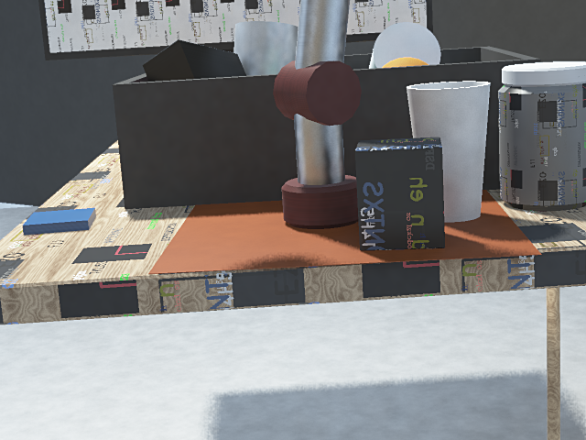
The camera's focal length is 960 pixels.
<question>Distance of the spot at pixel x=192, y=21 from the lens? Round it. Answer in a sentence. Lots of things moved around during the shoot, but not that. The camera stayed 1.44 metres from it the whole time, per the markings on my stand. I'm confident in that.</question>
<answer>The spot at pixel x=192, y=21 sits 1.44 metres from the camera.</answer>
